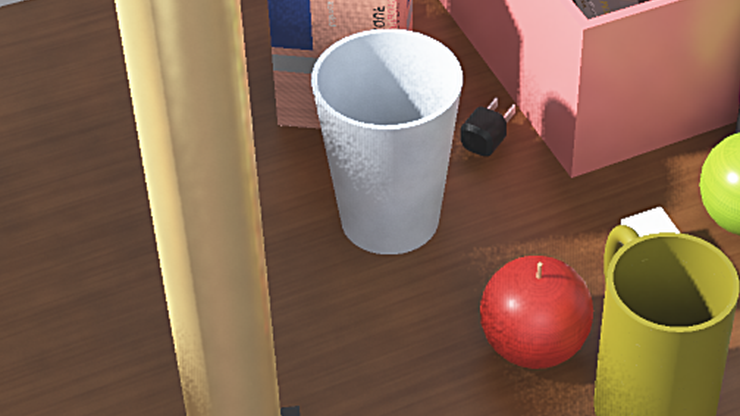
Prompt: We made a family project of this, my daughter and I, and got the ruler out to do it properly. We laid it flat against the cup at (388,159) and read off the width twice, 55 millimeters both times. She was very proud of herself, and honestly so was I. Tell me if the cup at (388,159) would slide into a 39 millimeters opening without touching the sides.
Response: no

